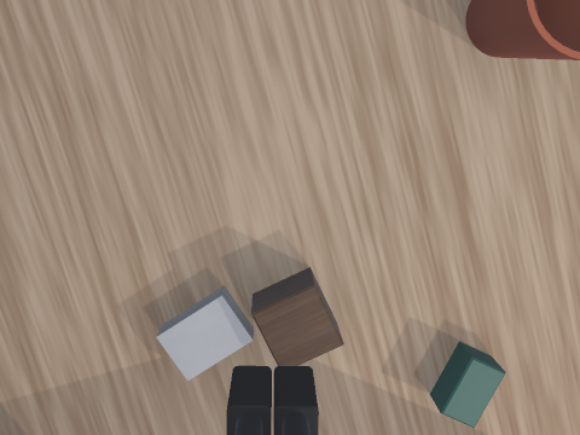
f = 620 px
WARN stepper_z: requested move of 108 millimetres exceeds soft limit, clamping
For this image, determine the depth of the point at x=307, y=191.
The camera is 399 millimetres from the point at x=307, y=191.
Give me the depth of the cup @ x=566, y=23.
It's roughly 350 millimetres from the lens.
